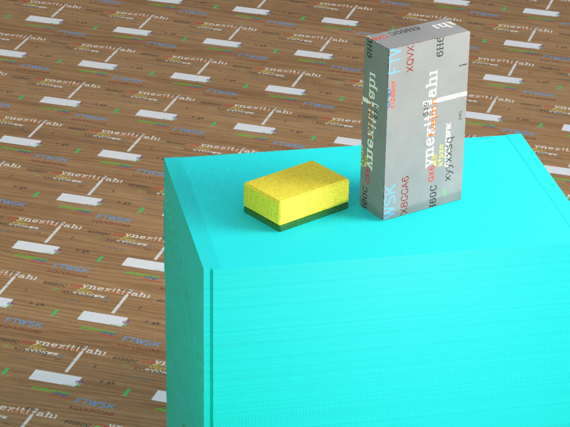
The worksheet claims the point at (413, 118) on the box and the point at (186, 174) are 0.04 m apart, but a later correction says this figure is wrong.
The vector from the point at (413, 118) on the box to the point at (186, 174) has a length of 0.25 m.
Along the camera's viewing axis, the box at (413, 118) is 2.1 m out.
